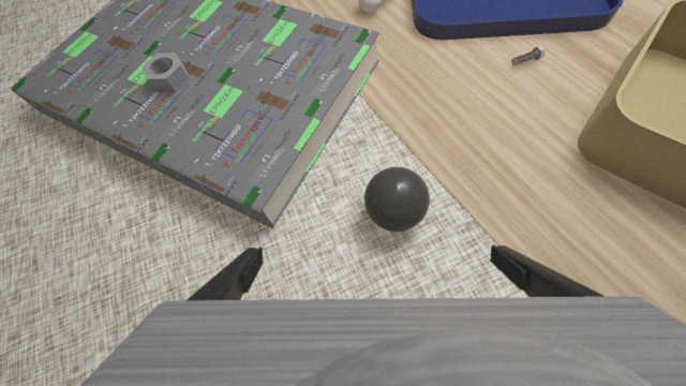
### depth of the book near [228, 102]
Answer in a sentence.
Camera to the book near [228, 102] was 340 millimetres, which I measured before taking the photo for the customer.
The stated value is 340 millimetres.

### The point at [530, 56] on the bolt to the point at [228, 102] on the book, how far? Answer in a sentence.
I get 321 millimetres.

